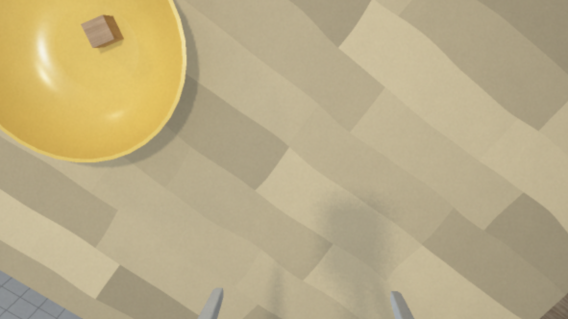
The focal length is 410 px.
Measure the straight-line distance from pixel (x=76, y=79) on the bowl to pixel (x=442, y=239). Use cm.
37 centimetres
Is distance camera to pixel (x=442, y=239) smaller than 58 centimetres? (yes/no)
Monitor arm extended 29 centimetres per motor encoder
yes
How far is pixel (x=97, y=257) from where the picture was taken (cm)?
42 centimetres
